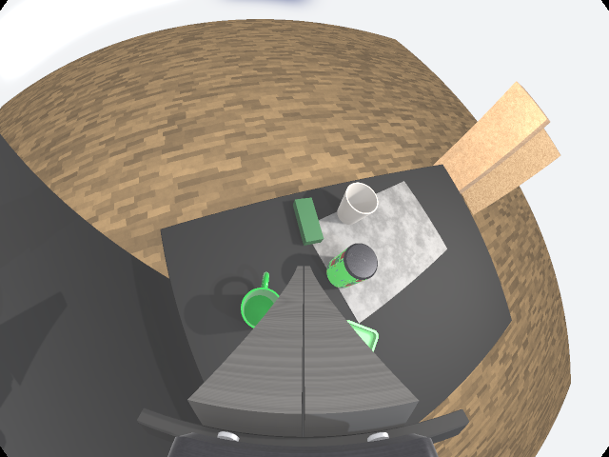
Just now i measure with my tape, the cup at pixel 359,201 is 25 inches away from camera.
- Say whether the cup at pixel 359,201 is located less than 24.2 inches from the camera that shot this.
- nope
